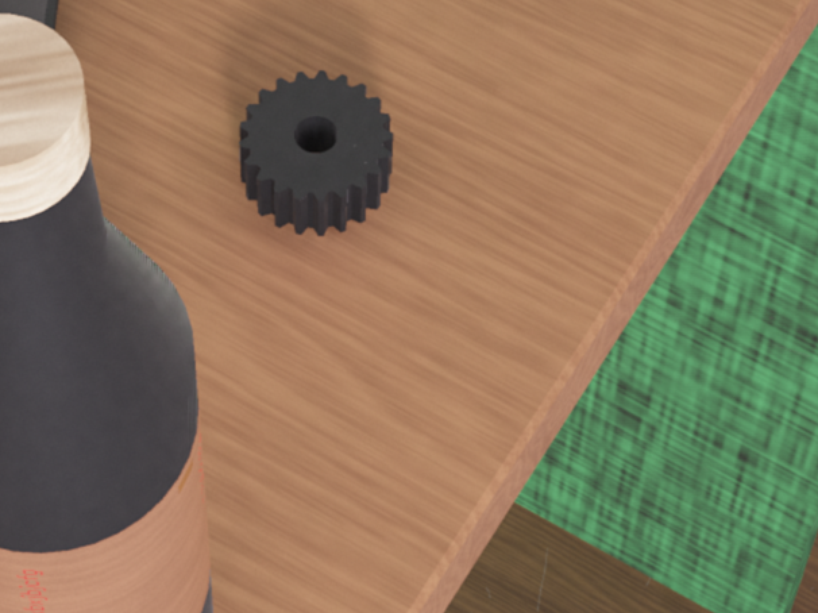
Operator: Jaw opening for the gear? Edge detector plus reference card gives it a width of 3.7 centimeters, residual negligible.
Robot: 3.7 centimeters
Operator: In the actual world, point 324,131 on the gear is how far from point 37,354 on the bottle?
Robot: about 22.3 centimeters
